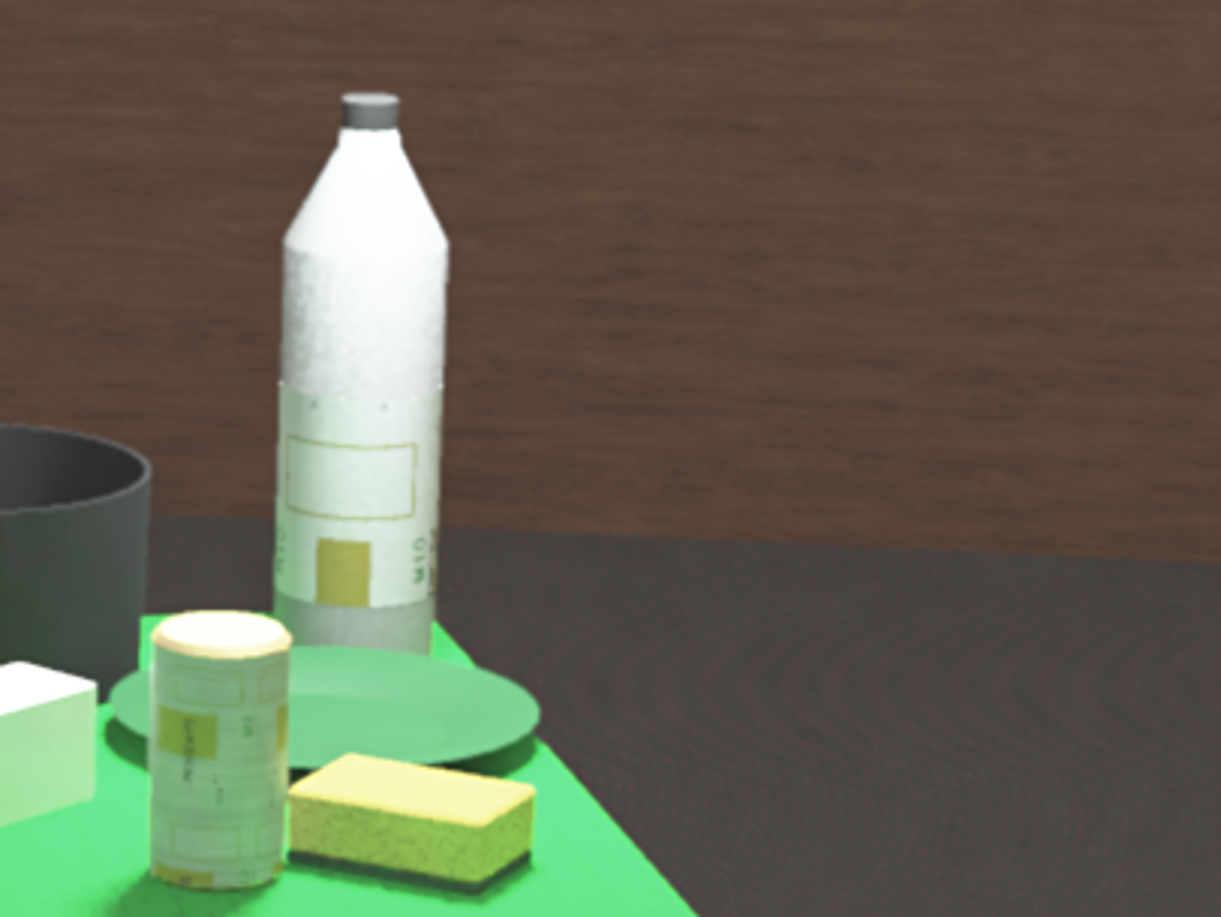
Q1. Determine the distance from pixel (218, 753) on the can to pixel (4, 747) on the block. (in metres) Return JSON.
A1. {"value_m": 0.15}

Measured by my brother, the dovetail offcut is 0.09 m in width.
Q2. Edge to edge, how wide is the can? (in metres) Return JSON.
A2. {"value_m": 0.06}

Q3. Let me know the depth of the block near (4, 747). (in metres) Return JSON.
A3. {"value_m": 2.64}

